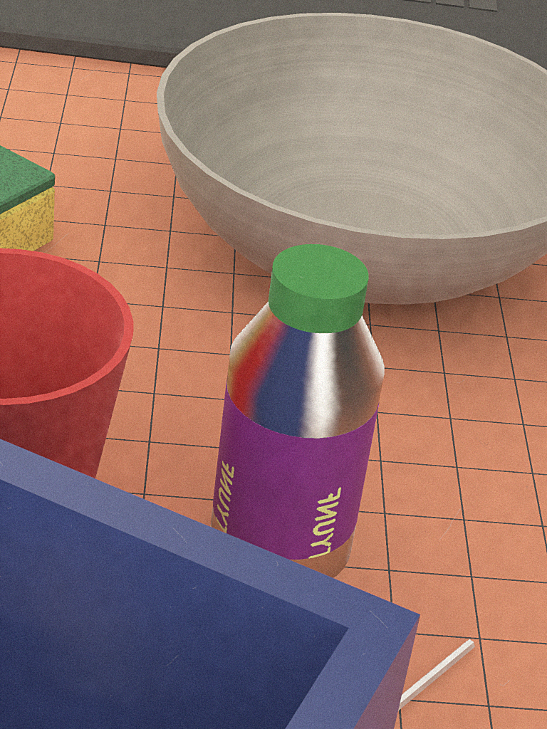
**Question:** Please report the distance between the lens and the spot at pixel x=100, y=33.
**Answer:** ~84 cm

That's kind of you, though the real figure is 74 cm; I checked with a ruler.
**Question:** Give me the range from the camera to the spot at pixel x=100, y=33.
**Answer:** 74 cm

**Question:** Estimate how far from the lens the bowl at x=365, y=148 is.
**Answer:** ~68 cm

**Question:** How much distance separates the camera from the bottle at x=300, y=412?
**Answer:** ~44 cm

